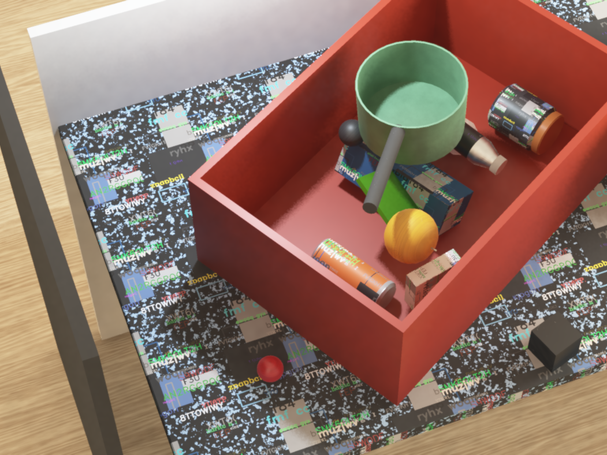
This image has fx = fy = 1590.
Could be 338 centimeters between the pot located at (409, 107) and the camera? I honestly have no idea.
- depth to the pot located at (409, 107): 249 centimeters.
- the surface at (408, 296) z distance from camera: 243 centimeters.
